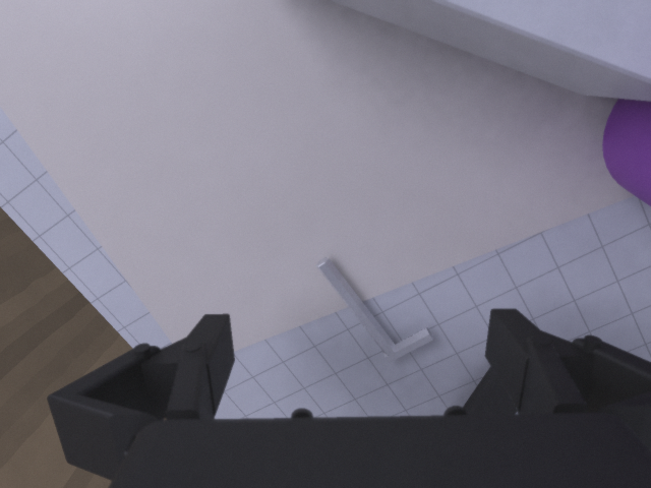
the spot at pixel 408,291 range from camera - 19 centimeters
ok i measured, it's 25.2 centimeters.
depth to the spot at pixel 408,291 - 25.2 centimeters
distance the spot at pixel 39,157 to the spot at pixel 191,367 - 16.8 centimeters
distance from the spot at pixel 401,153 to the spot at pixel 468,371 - 15.1 centimeters
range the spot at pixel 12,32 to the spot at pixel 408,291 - 25.1 centimeters
